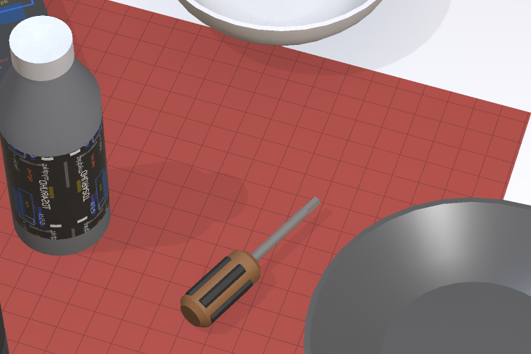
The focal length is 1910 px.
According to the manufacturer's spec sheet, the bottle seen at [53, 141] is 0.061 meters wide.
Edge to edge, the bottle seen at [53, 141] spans 0.061 meters.
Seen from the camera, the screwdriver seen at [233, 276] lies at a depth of 1.167 meters.
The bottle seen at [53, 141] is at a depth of 1.114 meters.
